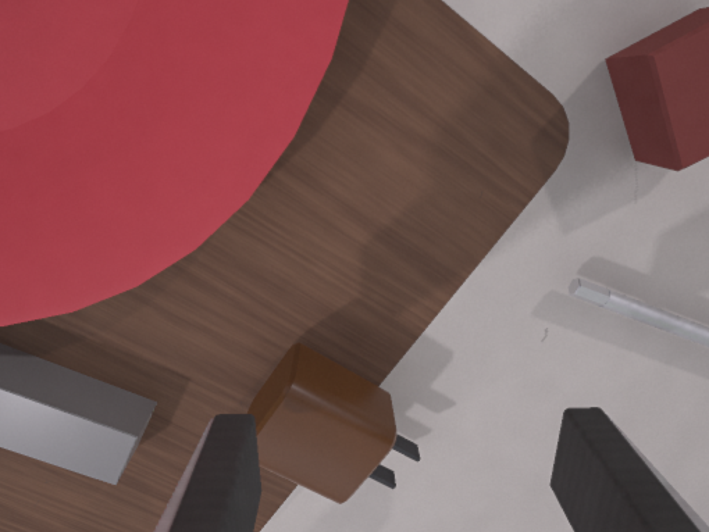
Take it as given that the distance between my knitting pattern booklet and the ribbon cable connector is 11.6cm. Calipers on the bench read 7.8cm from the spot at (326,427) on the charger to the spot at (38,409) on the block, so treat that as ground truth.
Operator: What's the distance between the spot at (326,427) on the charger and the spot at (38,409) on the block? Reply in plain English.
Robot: You said it's 7.8cm.
